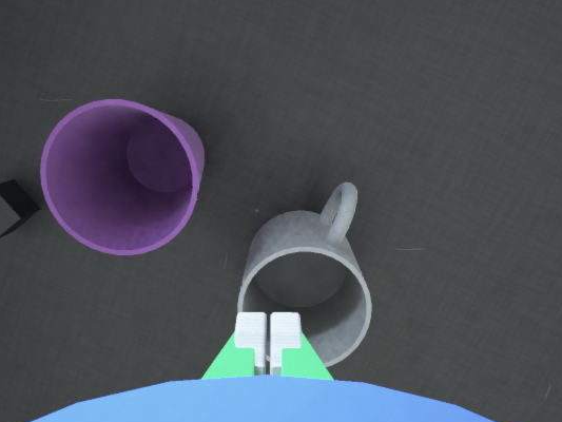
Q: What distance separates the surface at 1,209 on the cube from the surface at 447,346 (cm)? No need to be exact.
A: 36 cm
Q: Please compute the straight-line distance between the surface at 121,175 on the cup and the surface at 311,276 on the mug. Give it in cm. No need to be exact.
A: 16 cm
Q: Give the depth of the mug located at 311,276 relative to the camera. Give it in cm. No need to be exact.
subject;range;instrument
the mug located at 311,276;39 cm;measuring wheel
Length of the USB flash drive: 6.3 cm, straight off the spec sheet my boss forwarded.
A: 39 cm
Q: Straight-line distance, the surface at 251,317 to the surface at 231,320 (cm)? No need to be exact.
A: 29 cm
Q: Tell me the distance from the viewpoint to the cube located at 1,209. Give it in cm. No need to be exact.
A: 35 cm
